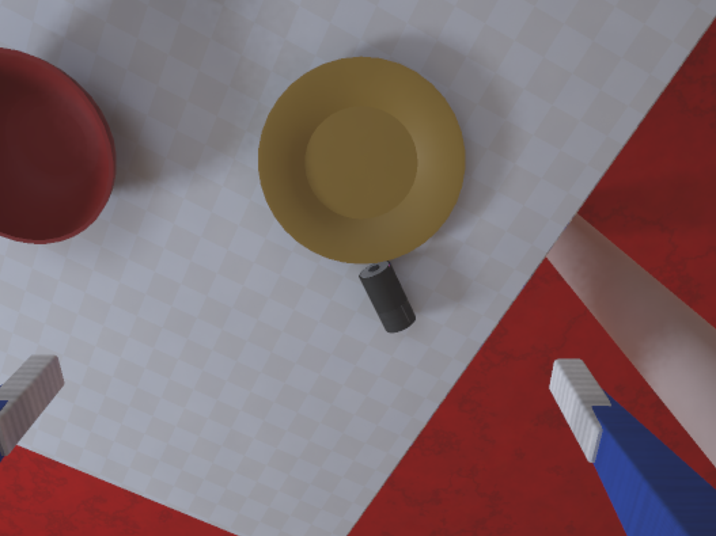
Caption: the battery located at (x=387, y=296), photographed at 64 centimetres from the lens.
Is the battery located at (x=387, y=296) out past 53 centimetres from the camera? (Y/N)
Y
